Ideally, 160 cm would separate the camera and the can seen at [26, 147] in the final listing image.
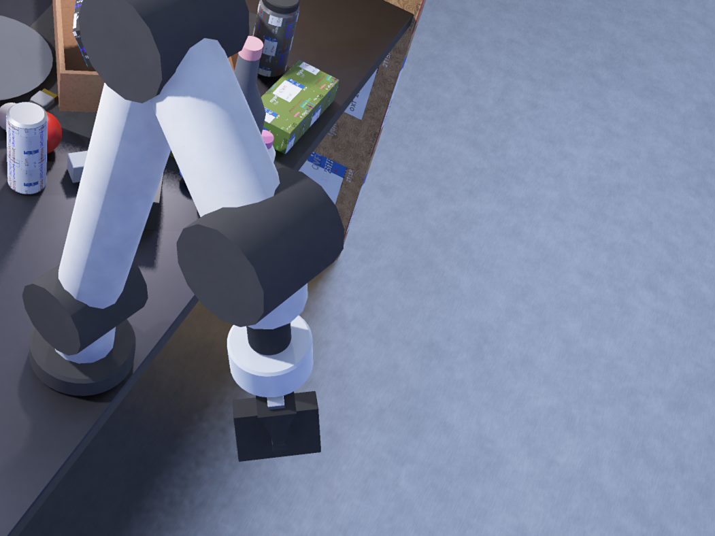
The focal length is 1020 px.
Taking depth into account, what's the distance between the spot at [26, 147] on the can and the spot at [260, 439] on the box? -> 57.7 cm
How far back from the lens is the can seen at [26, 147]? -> 140.1 cm
